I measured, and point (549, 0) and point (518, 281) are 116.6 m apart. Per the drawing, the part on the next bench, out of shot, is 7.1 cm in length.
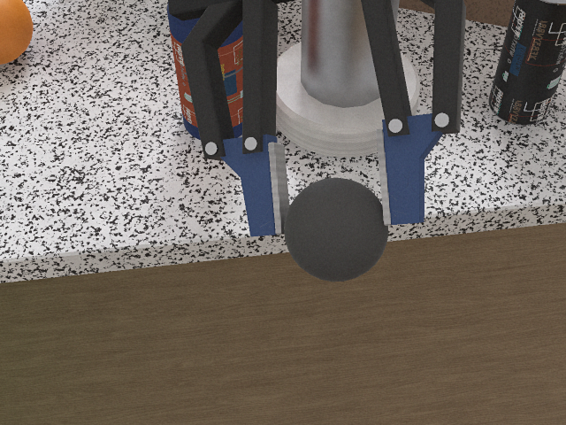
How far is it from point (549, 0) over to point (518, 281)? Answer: That 116.6 m doesn't fit this picture. I'd estimate 116.6 cm.
